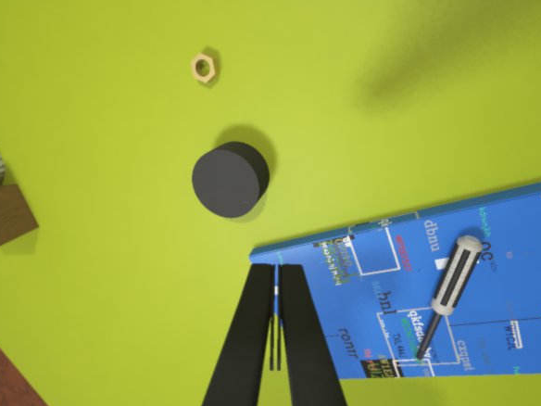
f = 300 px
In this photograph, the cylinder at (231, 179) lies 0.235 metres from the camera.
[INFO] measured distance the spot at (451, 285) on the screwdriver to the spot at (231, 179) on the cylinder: 0.183 metres
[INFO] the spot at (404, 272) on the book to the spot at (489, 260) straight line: 0.06 metres
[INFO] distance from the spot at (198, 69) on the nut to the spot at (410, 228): 0.206 metres
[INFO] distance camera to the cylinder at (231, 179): 0.235 metres
